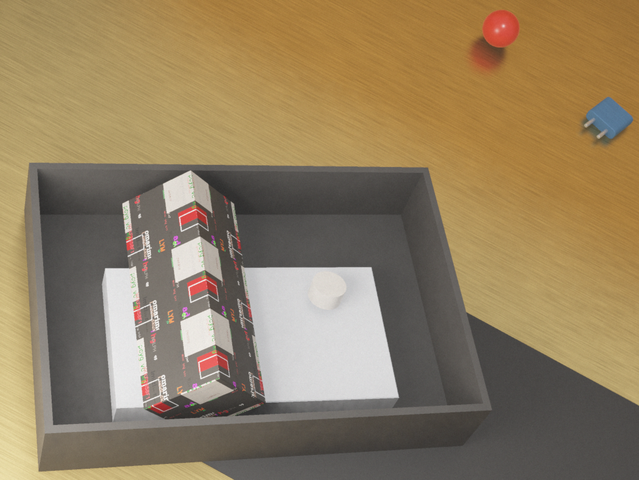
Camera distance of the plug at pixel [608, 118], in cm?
139.9
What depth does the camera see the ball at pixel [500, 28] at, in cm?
140.5
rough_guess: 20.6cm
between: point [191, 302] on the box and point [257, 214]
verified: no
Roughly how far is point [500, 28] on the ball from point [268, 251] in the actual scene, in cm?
41.4
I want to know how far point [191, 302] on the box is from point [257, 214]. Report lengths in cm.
20.2
